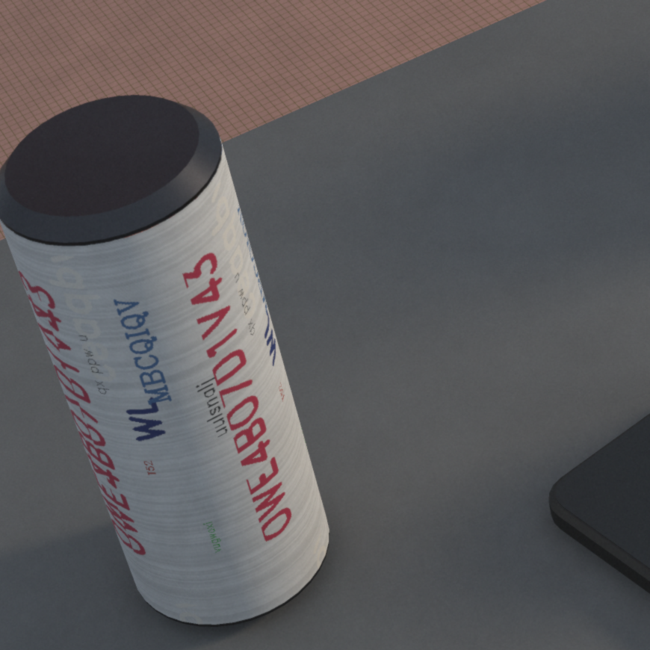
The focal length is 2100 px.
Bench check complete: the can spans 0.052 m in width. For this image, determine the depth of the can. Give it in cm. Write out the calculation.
Physical span ≈ 5.2 cm (given)
Endpoints: (66, 399), (271, 322)
Span in pixels = sqrt((271 - 66)^2 + (399 - 322)^2) = 219 px
Depth = focal length * physical span / span in pixels = 2100 * 5.2 / 219 = 49.9 cm
